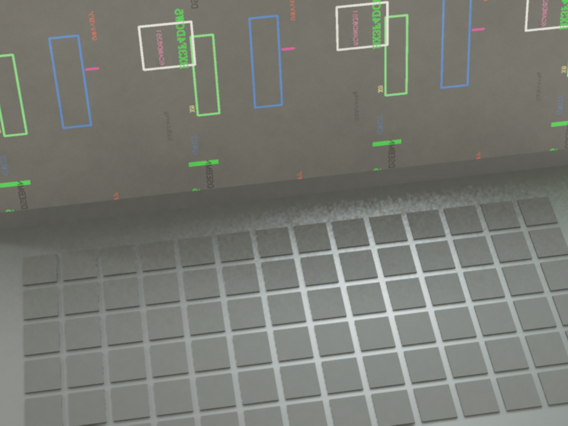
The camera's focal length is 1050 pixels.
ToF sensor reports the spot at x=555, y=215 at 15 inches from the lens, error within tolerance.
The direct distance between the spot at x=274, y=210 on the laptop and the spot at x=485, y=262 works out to 3 inches.
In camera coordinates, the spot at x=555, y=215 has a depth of 15 inches.
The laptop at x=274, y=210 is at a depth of 15 inches.
